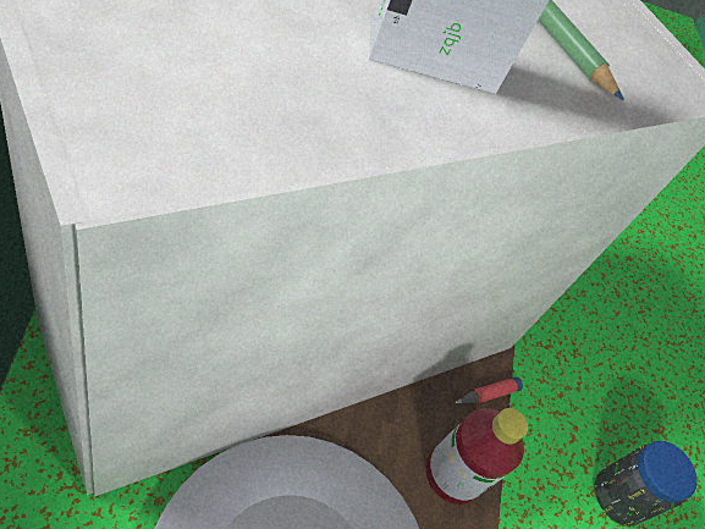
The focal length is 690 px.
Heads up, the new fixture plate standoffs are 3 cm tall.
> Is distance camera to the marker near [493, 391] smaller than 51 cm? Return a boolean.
False
